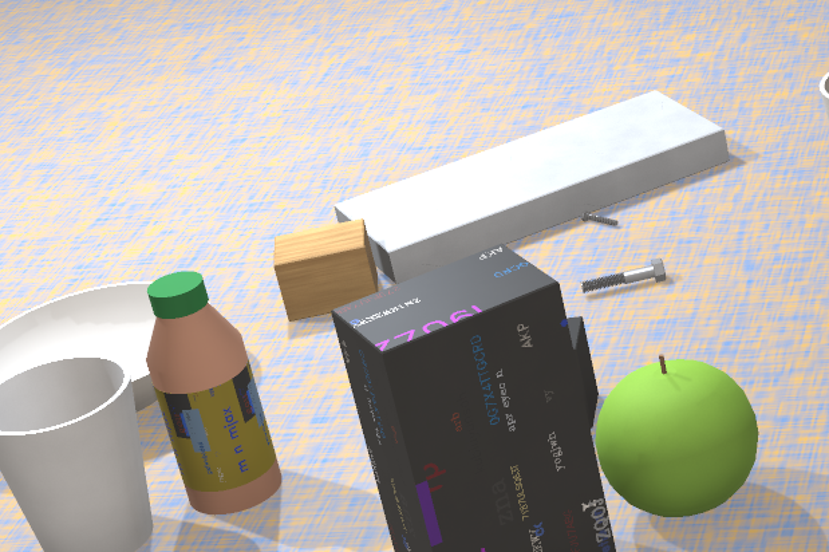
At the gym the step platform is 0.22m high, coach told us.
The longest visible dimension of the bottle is 0.14m.
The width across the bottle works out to 0.05m.
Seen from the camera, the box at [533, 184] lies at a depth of 1.59m.
